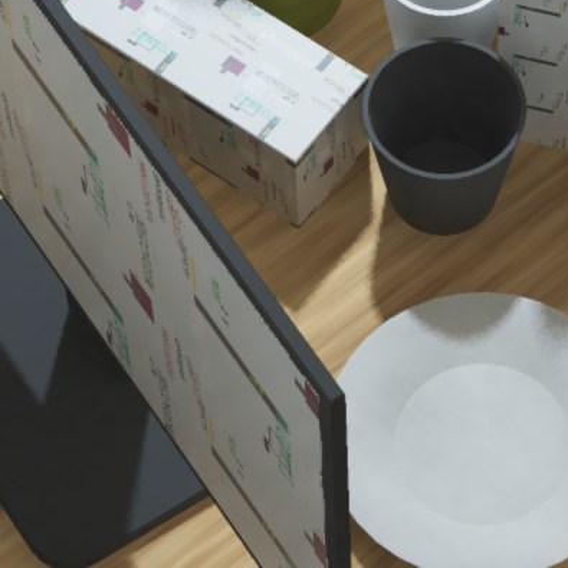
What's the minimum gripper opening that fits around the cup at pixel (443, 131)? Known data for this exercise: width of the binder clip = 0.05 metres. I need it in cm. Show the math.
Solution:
Distance from the camera ~ 189.7 cm
Endpoints: (376, 158), (524, 108)
Span in the image = sqrt((524 - 376)**2 + (158 - 108)**2) = 156 px
Focal length ~ 3420 px
Real span = distance from the camera * span in the image / focal length = 189.7 * 156 / 3420 = 8.7 cm
